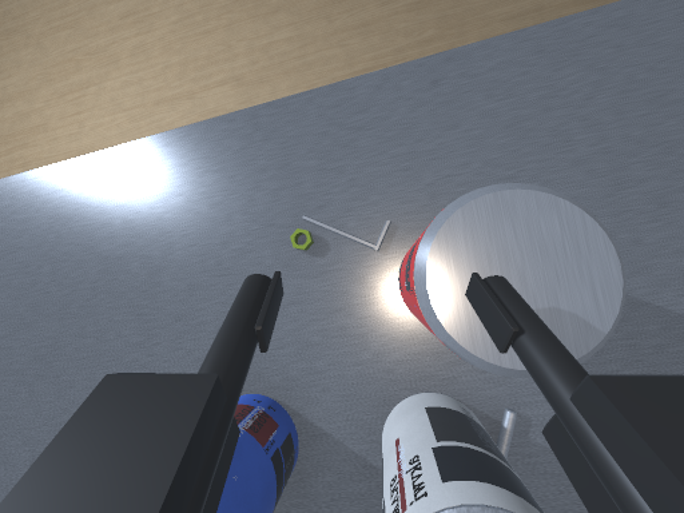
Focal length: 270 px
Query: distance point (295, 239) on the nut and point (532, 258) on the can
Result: 166 mm
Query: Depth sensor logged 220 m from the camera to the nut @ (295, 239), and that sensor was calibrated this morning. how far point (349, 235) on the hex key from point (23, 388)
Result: 341 mm
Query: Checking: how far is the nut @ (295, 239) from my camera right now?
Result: 220 m can't be right. It looks like about 222 mm.
